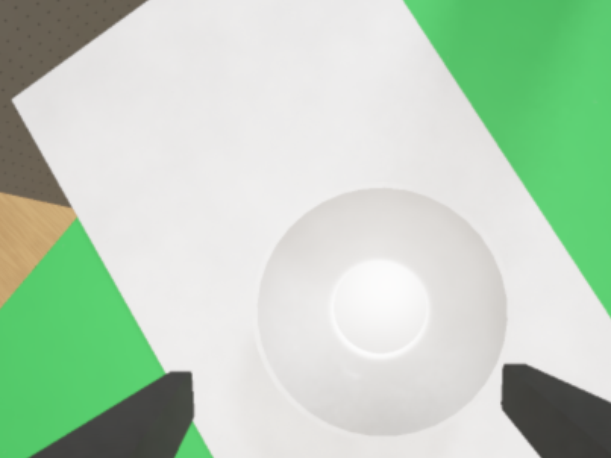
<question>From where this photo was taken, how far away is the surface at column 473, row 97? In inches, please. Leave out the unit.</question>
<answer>12.1</answer>
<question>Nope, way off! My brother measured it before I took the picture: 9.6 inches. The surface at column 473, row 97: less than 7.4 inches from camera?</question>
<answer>No.</answer>
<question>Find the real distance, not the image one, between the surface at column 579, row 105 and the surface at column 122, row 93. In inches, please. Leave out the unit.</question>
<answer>9</answer>
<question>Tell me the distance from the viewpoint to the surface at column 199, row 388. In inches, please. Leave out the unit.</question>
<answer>9.8</answer>
